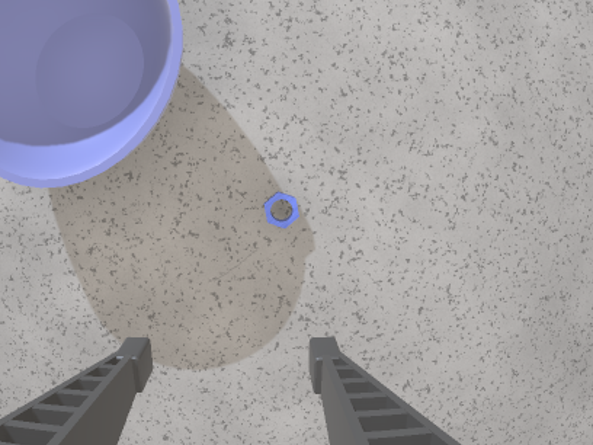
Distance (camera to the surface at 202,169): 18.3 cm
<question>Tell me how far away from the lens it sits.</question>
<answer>18.3 cm, going by the figure you gave.</answer>
